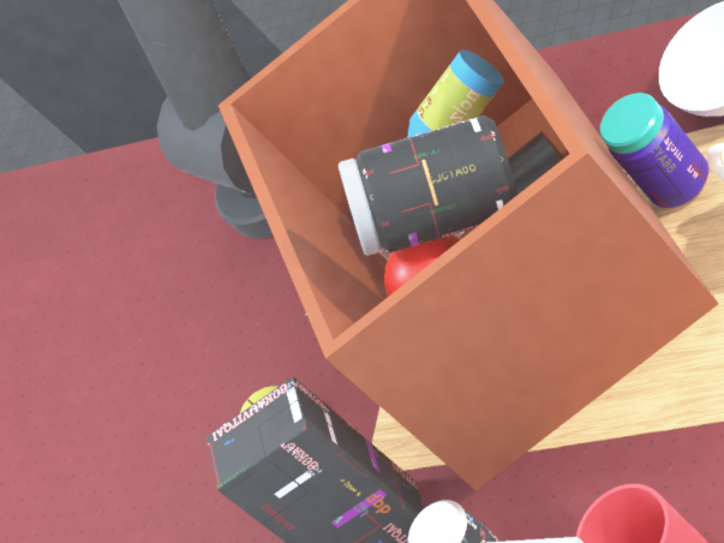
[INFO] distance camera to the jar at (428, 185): 1.55m
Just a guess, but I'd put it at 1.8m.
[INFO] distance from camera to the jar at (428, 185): 1.55m
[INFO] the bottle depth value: 1.7m
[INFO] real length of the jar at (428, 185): 0.13m
